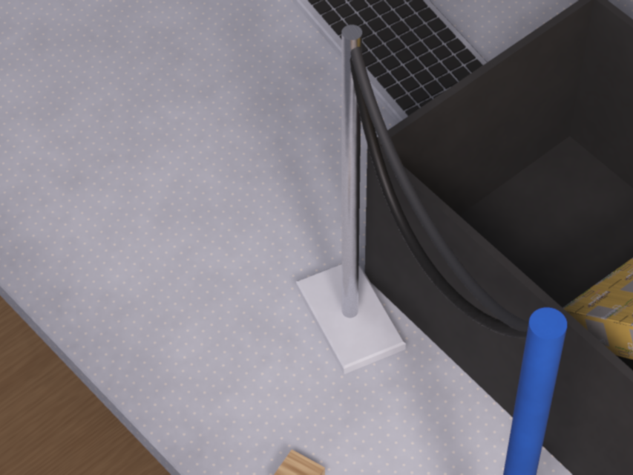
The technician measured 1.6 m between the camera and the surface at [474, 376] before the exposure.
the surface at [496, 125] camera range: 1.64 m
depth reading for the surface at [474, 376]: 1.6 m
